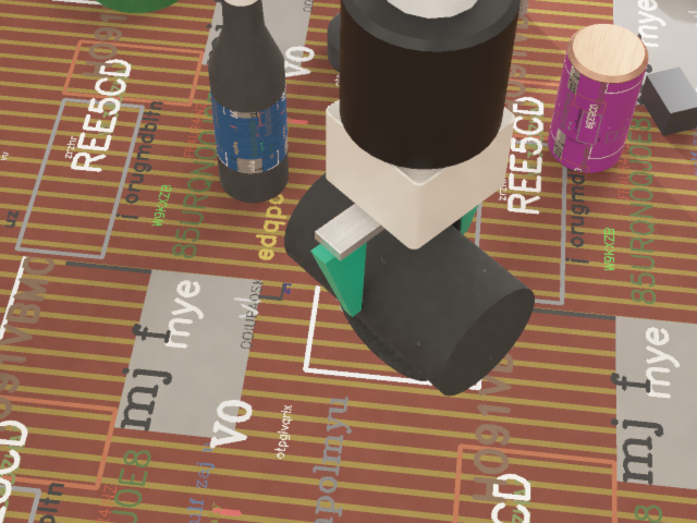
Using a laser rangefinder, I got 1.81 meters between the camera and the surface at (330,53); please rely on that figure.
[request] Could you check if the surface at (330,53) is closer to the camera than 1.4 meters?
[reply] no
